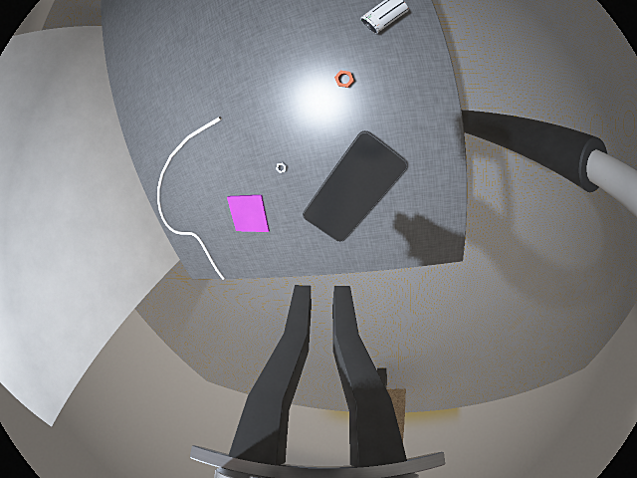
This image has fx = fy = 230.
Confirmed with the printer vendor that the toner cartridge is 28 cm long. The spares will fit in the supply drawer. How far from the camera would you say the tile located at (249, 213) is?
Its depth is about 34.5 cm.
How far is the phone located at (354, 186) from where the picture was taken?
That's 28.2 cm.
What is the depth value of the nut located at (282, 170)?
I'd say 29.4 cm.
